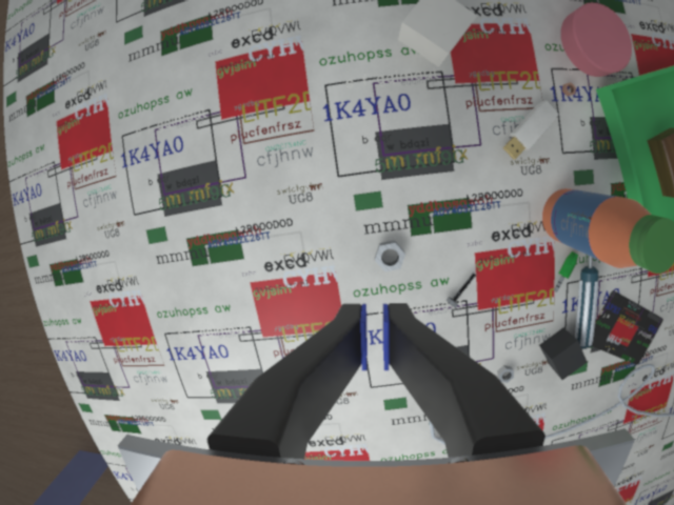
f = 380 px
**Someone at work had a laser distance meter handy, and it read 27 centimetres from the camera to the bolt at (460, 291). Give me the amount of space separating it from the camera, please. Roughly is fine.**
27 centimetres

